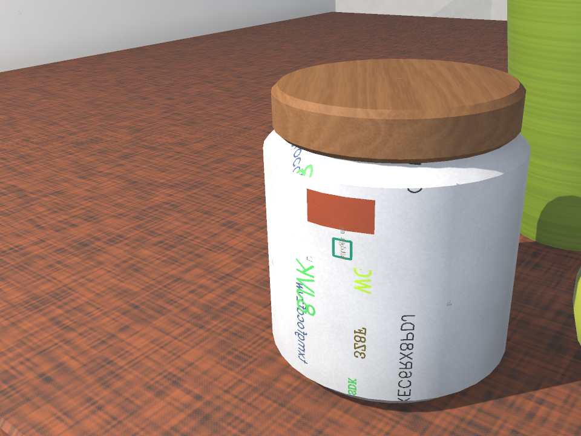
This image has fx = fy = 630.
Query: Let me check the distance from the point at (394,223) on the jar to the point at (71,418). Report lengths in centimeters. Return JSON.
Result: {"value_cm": 12.2}
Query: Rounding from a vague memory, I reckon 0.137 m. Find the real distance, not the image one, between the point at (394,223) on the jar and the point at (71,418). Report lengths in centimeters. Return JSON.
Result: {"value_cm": 12.2}
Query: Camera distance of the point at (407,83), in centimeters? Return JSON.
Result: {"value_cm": 19.4}
